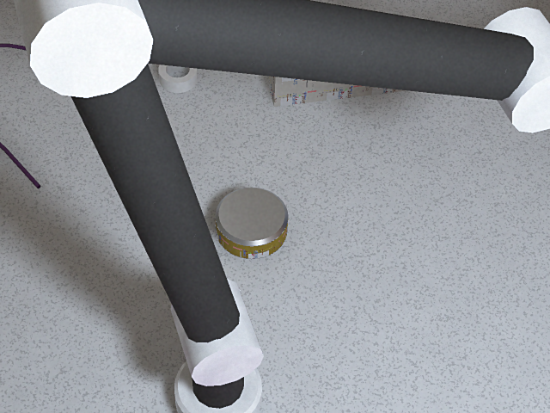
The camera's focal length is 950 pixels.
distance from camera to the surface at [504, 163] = 47.6 inches.
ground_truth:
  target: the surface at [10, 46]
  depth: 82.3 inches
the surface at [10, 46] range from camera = 82.3 inches.
